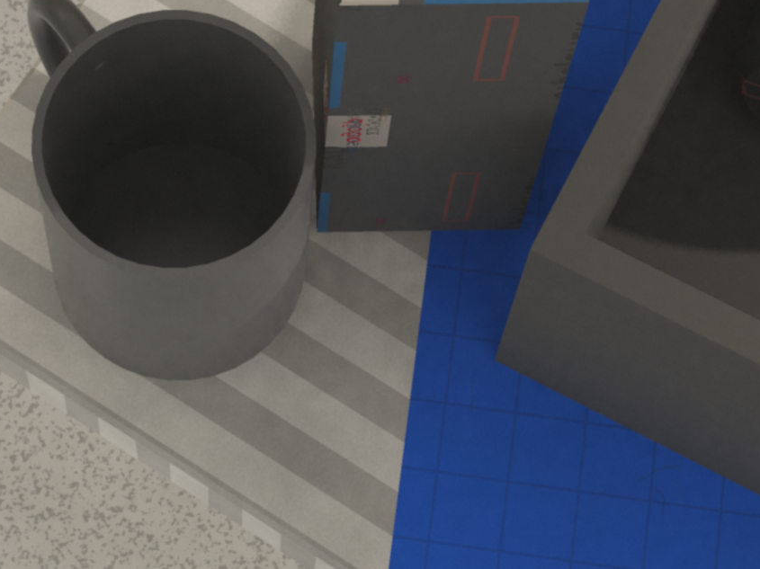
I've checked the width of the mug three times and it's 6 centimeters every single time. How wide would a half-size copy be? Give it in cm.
3 centimeters
